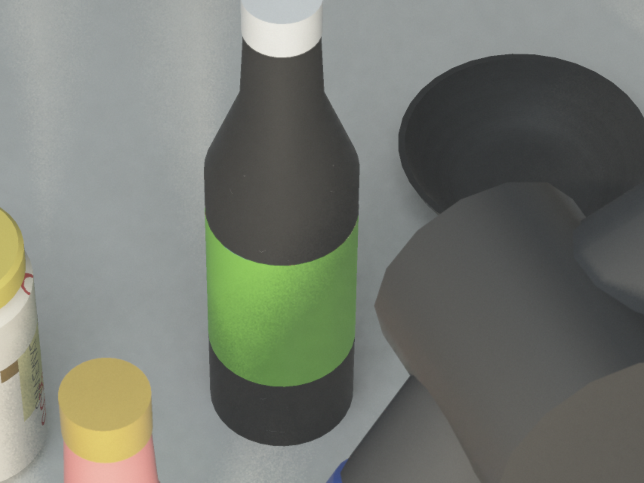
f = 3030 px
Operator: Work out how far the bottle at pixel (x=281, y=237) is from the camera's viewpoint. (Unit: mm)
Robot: Around 1150 mm
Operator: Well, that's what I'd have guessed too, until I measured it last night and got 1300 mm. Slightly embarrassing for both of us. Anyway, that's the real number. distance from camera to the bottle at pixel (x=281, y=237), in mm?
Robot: 1300 mm
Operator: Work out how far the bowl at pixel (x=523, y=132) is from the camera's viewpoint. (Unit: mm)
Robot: Around 1537 mm
